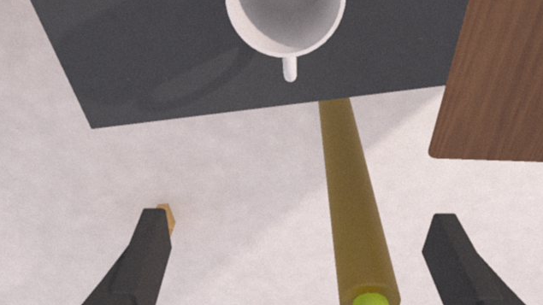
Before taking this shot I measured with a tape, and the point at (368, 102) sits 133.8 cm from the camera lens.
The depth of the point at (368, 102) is 133.8 cm.
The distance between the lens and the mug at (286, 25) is 34.7 cm.
